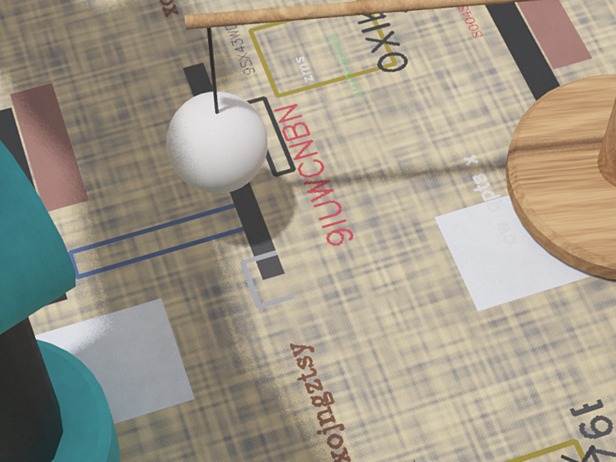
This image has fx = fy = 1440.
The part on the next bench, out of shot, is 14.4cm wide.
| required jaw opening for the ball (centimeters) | 3.9 |
